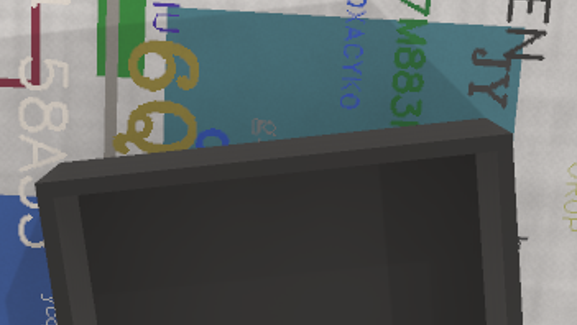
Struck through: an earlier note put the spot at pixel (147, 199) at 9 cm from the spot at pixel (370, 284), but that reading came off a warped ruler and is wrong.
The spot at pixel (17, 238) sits 28 cm from the camera.
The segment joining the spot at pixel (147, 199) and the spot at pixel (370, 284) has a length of 6.5 cm.
